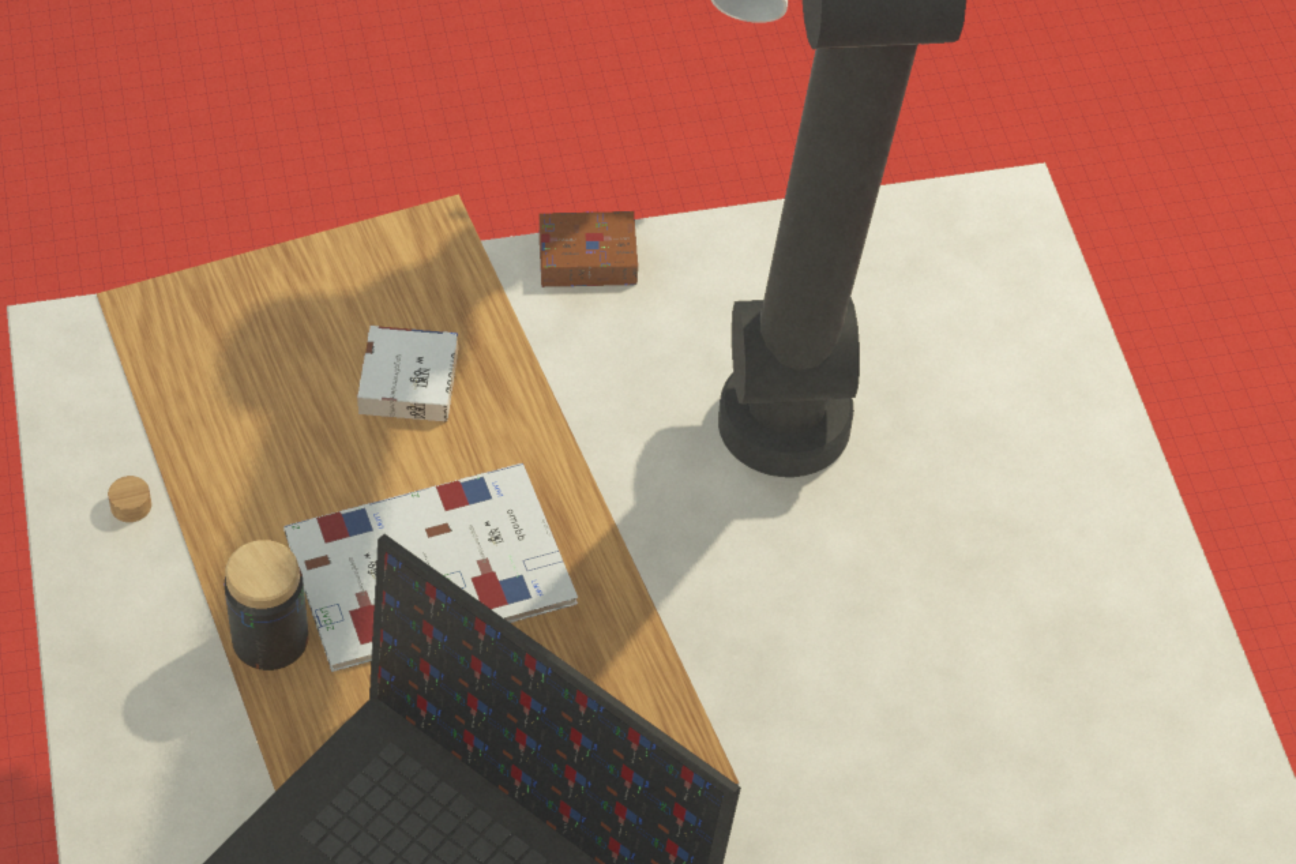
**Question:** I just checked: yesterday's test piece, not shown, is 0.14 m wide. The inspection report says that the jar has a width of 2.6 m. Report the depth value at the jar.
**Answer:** About 2.25 m.

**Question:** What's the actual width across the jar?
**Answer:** I think there's been a mix-up: it looks like 0.06 m, not 2.6 m.

